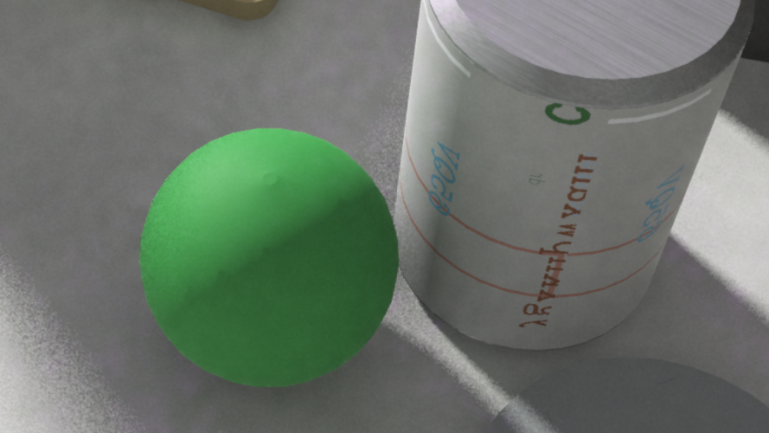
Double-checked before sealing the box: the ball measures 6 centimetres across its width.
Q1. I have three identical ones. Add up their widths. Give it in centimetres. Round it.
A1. 18 centimetres

